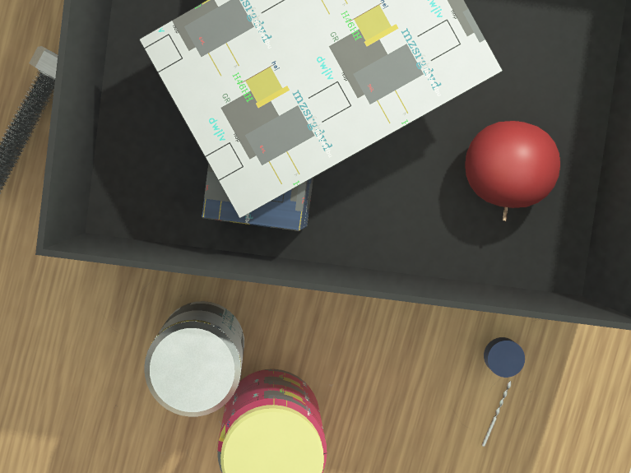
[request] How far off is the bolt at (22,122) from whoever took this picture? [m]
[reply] 0.857 meters.
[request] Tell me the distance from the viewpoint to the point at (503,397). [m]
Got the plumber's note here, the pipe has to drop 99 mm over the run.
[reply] 0.905 meters.
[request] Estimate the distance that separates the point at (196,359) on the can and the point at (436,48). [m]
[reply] 0.269 meters.
